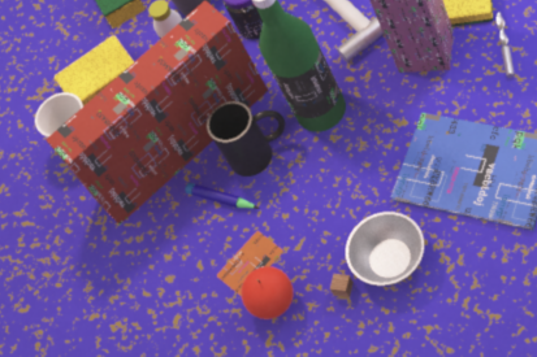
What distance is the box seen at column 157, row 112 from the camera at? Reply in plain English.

Its depth is about 2.01 m.

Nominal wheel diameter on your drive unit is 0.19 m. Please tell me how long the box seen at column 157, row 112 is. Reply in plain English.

Around 0.3 m long.

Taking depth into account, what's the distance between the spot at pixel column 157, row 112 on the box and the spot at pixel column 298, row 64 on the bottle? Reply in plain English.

Roughly 0.22 m.

